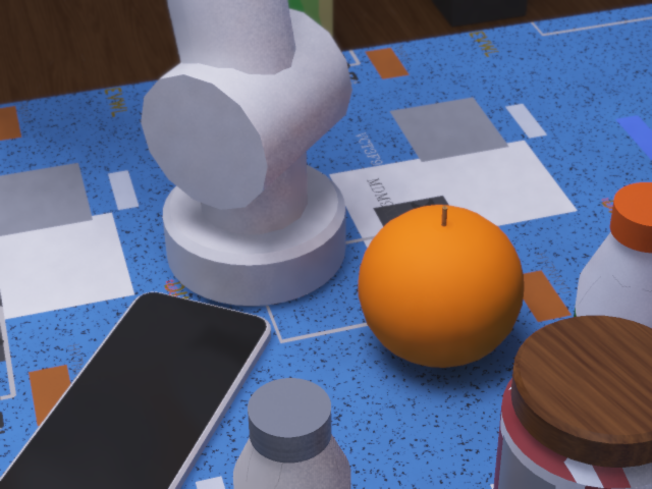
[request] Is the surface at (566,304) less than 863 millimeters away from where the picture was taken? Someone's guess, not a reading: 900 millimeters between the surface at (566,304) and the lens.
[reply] Yes.
